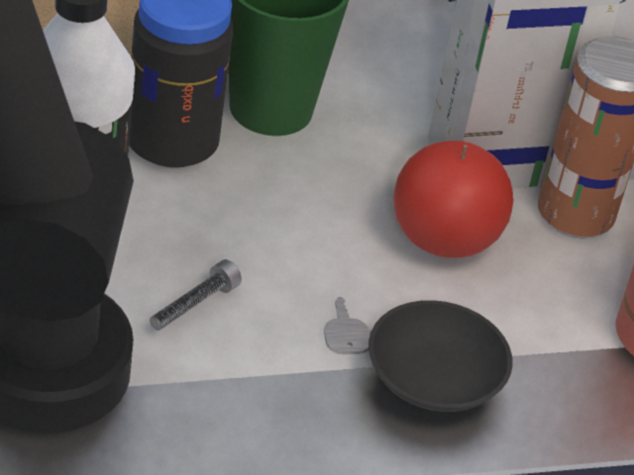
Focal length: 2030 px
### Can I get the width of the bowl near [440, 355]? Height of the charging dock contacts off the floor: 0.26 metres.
0.09 metres

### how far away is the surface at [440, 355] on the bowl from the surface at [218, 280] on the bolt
0.14 metres

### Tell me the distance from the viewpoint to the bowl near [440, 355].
1.25 metres

